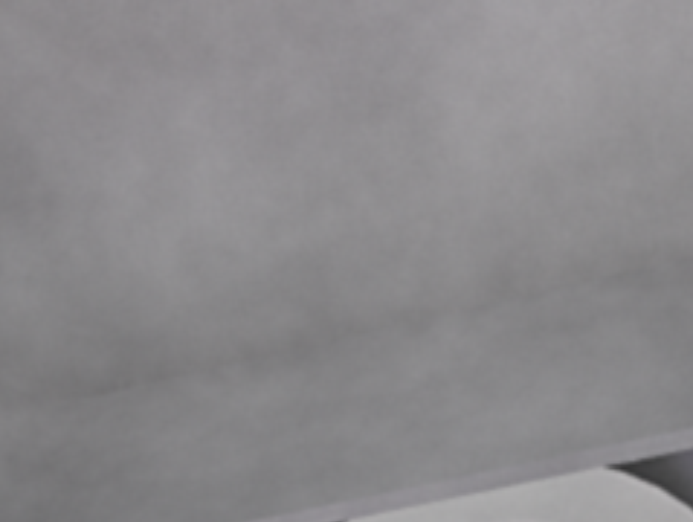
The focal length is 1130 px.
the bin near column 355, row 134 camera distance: 335 millimetres.
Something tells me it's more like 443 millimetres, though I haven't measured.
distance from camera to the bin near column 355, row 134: 335 millimetres.
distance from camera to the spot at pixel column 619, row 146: 333 millimetres.
